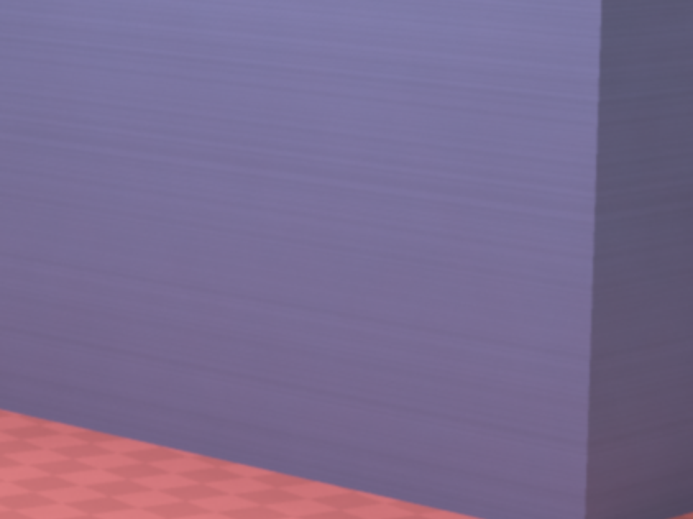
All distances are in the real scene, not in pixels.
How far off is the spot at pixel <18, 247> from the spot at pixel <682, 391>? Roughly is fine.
29 cm.

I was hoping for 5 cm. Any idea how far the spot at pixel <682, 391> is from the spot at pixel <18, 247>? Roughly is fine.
29 cm.

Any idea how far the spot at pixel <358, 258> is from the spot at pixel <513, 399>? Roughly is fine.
8 cm.

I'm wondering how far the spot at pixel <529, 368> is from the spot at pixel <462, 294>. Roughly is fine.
4 cm.

